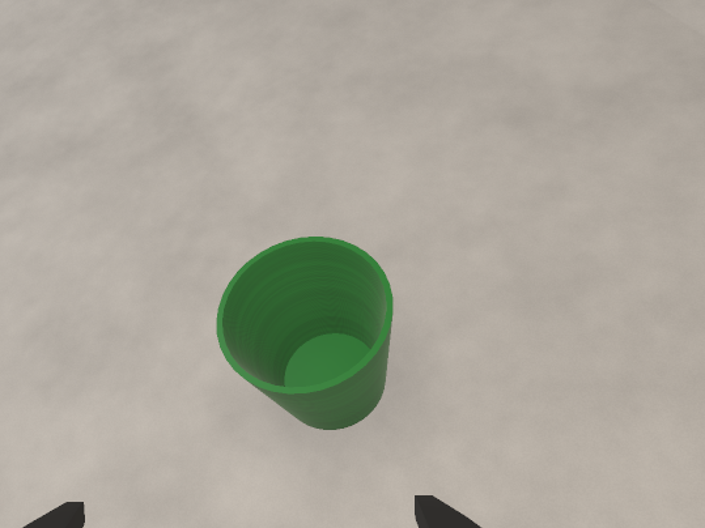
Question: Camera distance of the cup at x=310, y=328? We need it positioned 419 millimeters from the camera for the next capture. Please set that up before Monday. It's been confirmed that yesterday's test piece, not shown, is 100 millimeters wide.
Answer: 379 millimeters.

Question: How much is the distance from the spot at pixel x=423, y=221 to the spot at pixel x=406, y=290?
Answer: 50 millimeters.

